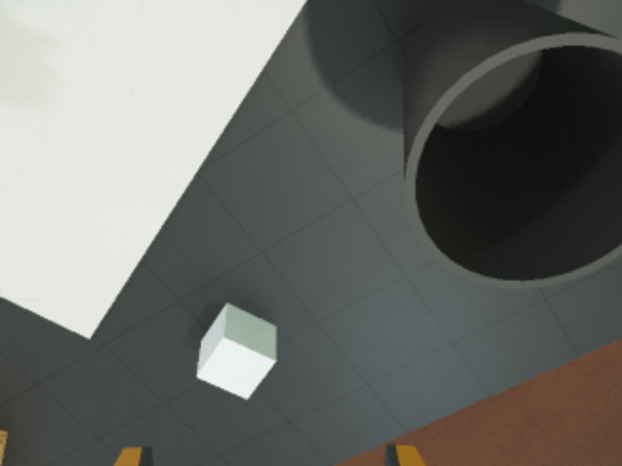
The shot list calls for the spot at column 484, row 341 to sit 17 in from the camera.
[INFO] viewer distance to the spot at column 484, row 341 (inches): 14
